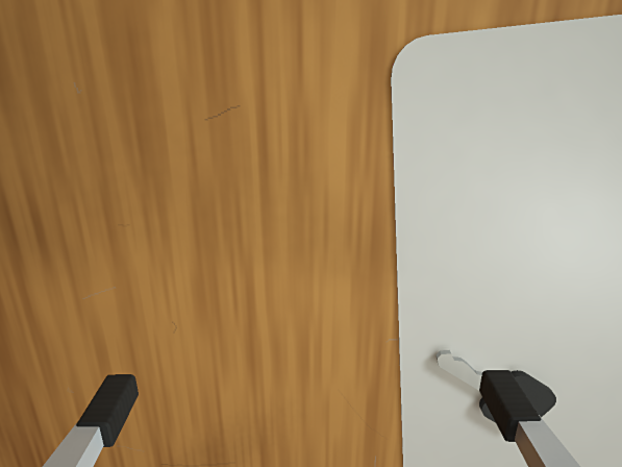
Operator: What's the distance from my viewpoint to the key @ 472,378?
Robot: Roughly 17.5 centimetres from the viewpoint.
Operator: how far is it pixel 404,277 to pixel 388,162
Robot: The distance is about 4.4 centimetres.
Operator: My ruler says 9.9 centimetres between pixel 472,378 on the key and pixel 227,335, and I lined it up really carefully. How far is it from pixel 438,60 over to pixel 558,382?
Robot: 13.8 centimetres
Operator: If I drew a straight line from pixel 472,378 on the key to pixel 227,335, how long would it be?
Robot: You said it's 9.9 centimetres.
